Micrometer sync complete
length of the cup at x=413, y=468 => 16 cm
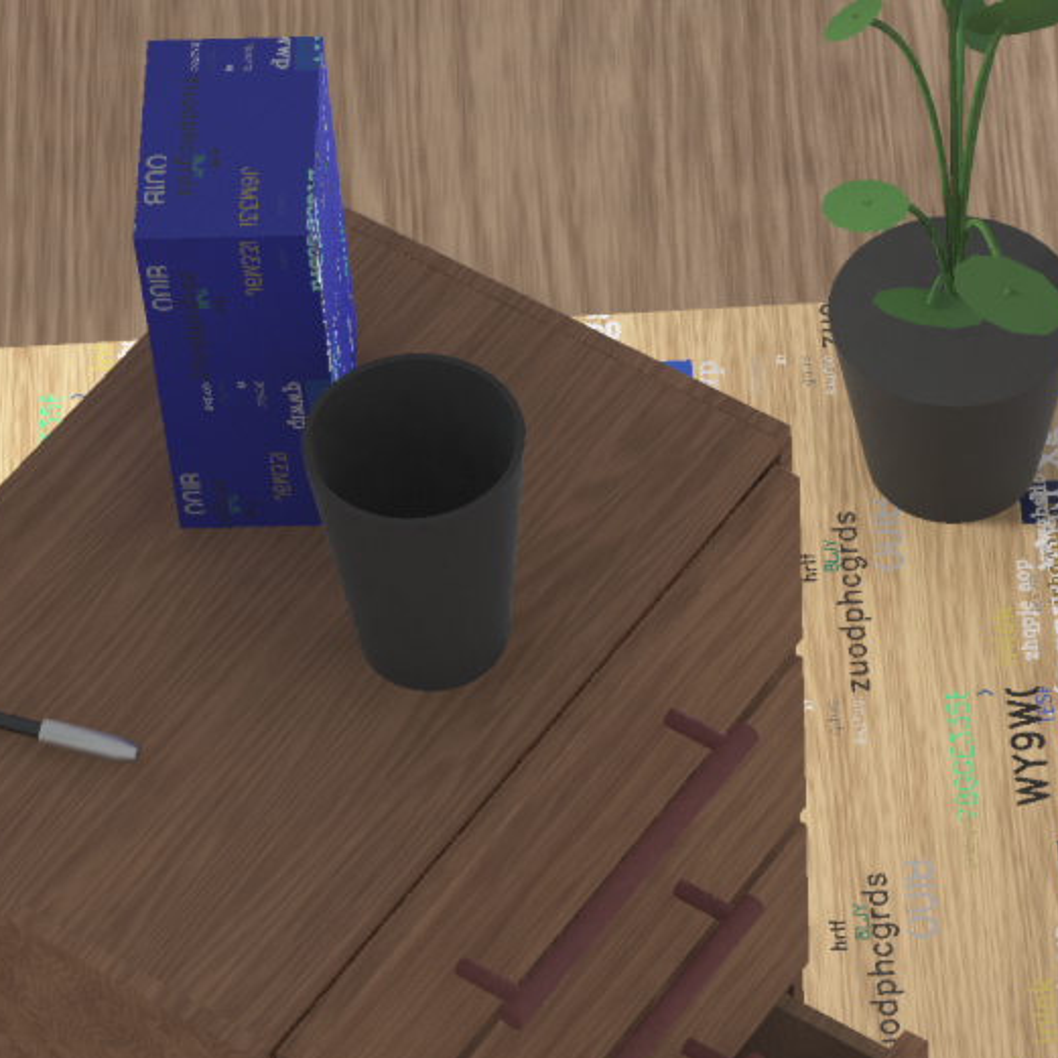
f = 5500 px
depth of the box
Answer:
around 252 cm
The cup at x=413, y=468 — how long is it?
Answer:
16 cm
